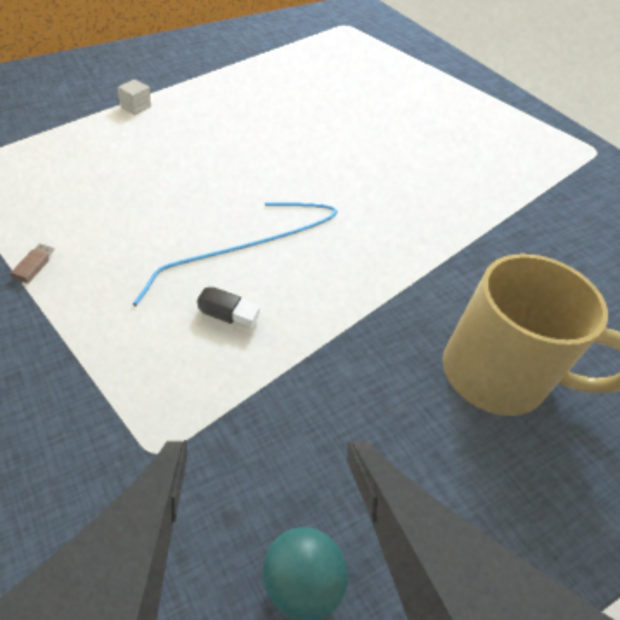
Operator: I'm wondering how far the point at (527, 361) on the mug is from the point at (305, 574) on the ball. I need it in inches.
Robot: 7
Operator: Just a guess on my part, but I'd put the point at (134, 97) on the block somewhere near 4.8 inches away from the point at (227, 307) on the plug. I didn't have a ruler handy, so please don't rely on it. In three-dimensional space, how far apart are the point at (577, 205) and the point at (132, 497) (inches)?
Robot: 20.8
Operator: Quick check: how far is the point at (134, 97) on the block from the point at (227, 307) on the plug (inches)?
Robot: 11.7
